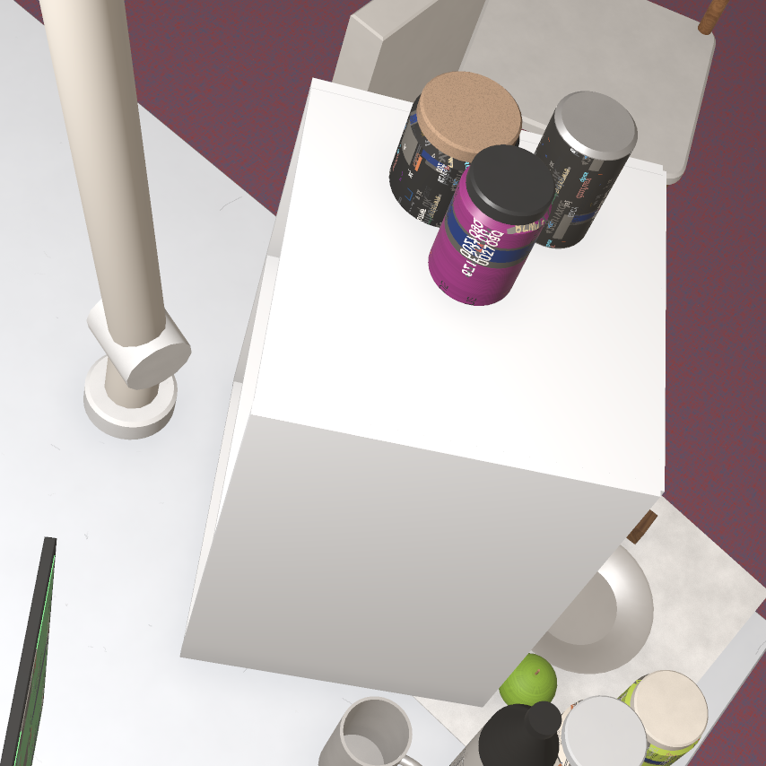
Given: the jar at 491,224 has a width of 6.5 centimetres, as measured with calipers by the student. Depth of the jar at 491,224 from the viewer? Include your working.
Real span = 6.5 cm (your figure)
Edge pixels: (449, 204), (533, 246)
Span in the image = sqrt((533 - 449)**2 + (246 - 204)**2) = 94 px
Focal length ~ 1470 px
Distance from the camera = focal length * real span / span in the image = 1470 * 6.5 / 94 = 101.6 cm
